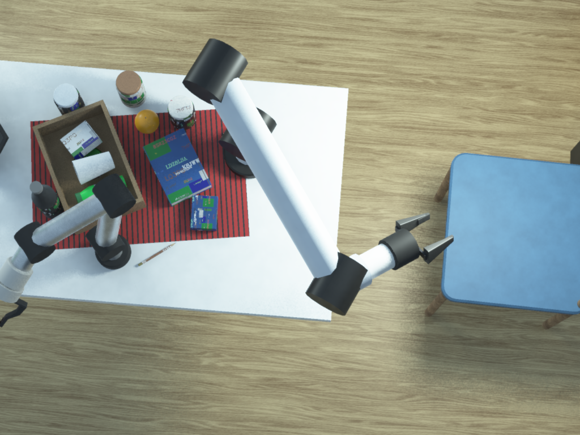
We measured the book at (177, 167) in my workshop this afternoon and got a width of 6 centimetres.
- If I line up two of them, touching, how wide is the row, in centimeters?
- 12 centimetres.
